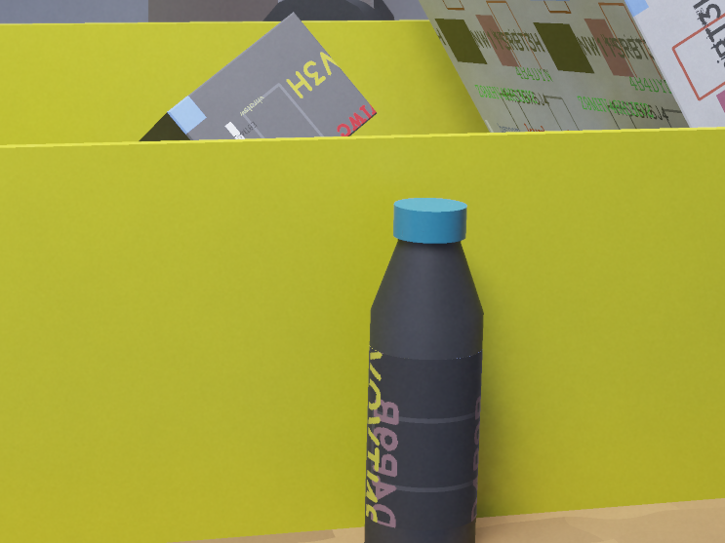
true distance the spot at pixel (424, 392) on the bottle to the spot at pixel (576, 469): 0.119 m
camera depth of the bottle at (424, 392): 0.988 m
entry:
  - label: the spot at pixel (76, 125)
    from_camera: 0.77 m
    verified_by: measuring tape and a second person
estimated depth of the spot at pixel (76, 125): 0.77 m
